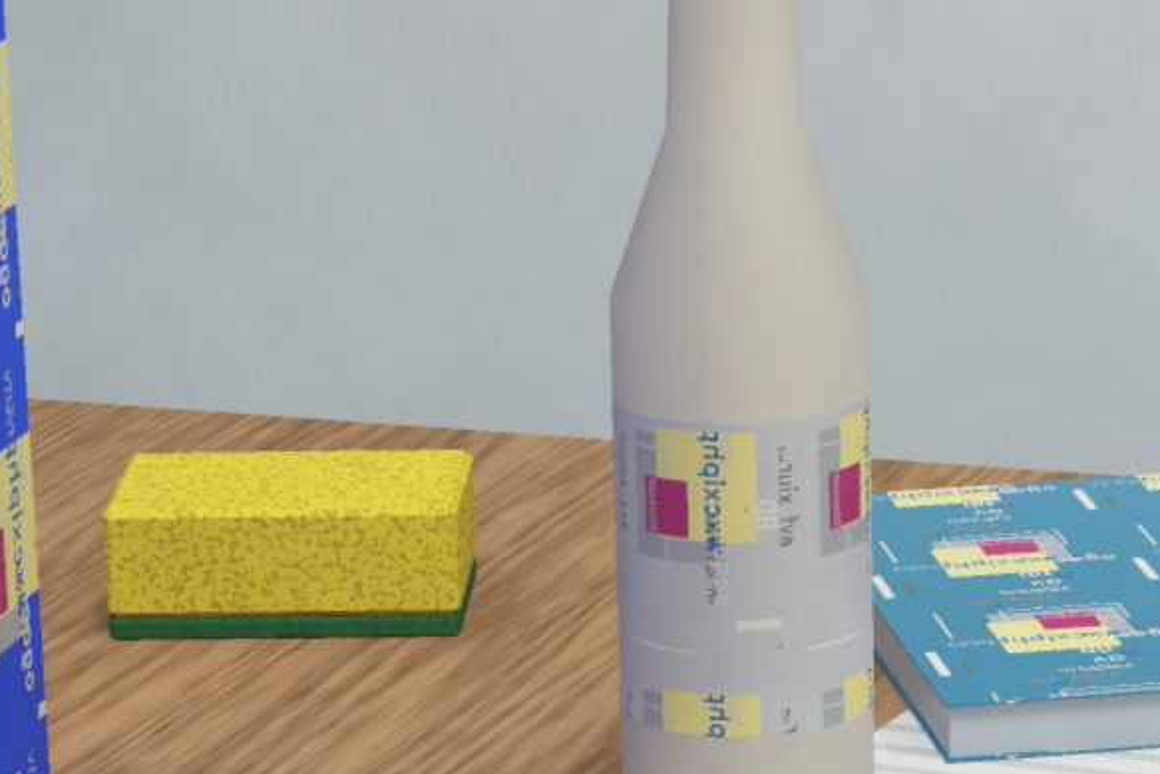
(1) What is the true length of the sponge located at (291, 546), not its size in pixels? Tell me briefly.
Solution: The overall length of the sponge located at (291, 546) works out to 0.1 m.
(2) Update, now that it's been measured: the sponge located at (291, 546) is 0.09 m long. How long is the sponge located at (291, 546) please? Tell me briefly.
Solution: The longest visible dimension of the sponge located at (291, 546) is 0.09 m.
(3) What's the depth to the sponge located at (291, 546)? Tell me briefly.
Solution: The range from the camera to the sponge located at (291, 546) is 1.44 m.
